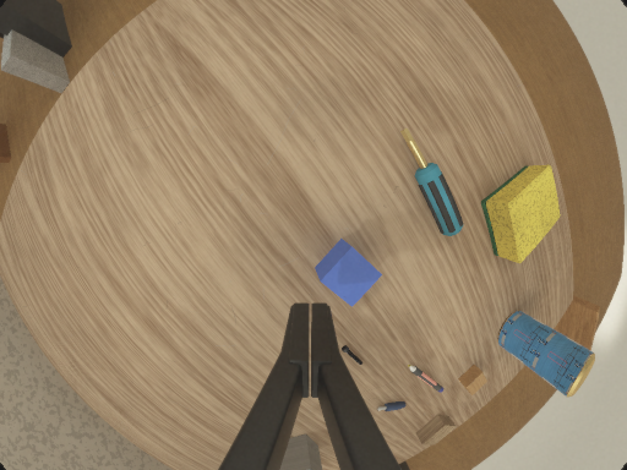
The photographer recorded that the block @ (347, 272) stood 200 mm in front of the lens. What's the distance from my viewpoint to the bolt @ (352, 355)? 253 mm.
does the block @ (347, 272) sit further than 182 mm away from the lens Yes.
